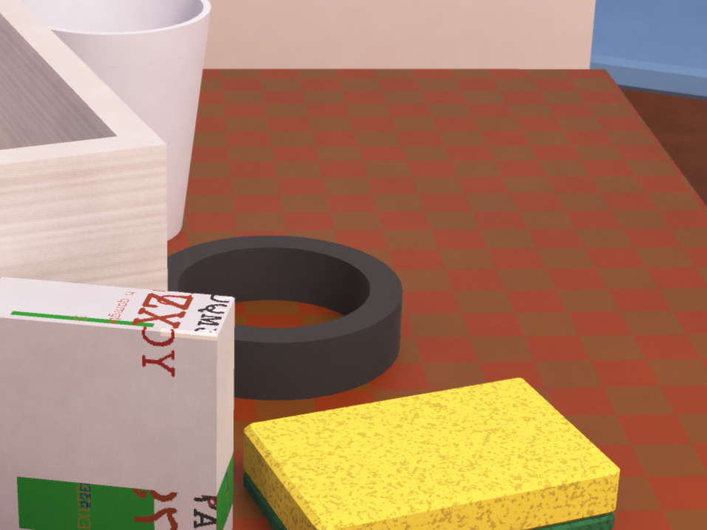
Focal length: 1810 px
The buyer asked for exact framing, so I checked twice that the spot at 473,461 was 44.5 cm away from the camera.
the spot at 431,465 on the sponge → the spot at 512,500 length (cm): 2.2
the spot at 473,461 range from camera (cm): 44.5
